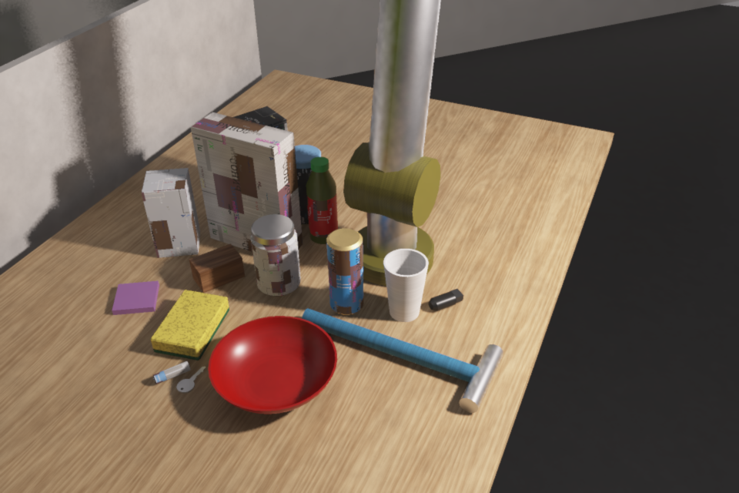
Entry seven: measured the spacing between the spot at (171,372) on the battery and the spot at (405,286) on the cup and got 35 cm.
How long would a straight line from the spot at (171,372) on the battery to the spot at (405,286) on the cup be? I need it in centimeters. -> 35 cm.
